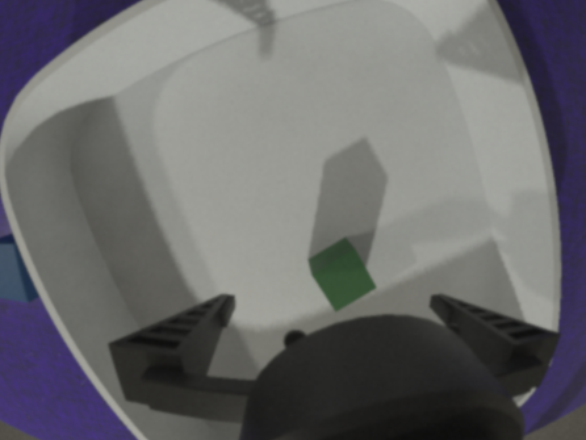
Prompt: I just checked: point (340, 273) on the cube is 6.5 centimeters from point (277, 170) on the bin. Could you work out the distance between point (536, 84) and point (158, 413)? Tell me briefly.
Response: As the crow flies, point (536, 84) to point (158, 413) is 35.2 centimeters.

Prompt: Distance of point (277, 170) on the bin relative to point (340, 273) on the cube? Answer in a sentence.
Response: The segment joining point (340, 273) on the cube and point (277, 170) on the bin has a length of 6.5 centimeters.

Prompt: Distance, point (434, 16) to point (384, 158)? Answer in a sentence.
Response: Taking depth into account, point (434, 16) and point (384, 158) are 9.4 centimeters apart.

